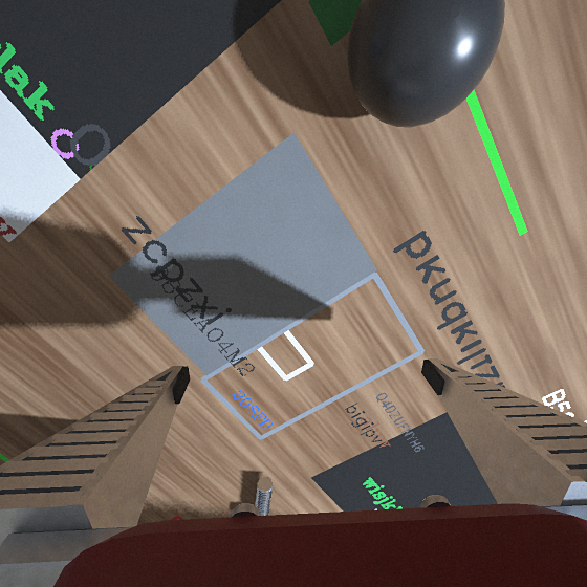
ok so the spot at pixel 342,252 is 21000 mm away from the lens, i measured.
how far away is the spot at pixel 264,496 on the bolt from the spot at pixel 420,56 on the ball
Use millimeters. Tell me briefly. approx 218 mm
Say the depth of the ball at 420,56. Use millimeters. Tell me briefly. Roughly 76 mm from the viewpoint.
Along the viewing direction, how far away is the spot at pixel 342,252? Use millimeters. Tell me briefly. I think there's been a mix-up: it looks like 136 mm, not 21000 mm.
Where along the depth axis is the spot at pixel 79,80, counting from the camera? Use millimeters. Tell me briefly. I'd estimate 110 mm.
